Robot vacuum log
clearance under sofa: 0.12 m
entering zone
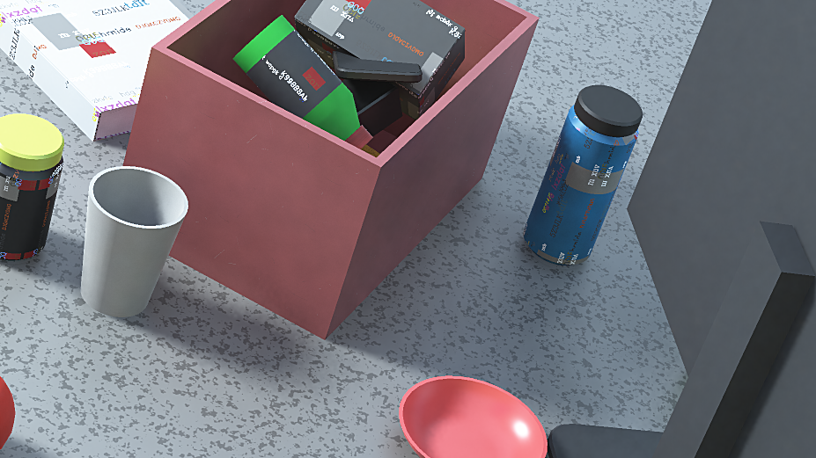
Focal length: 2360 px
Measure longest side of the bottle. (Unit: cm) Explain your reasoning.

Distance ≈ 181.0 cm
Edges: (257, 36), (355, 146)
Size in pixels = √((355 - 257)² + (146 - 36)²) = 147 px
True size = distance · size in pixels / focal length = 181.0 · 147 / 2360 = 11.3 cm
